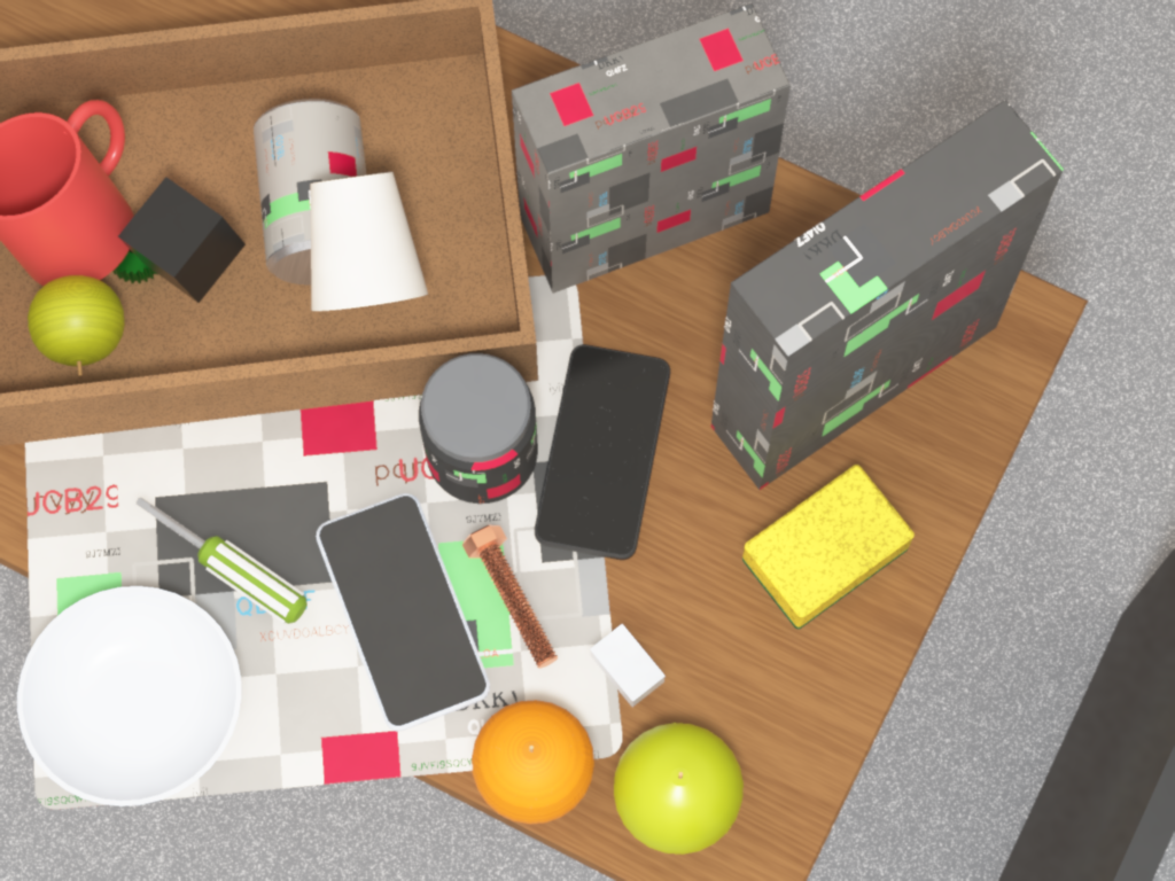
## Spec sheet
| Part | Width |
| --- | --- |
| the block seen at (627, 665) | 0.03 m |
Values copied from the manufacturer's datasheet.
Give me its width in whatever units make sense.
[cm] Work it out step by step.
Real size = 3.0 cm (from the question)
No estimate is needed, so the answer is 3.0 cm.
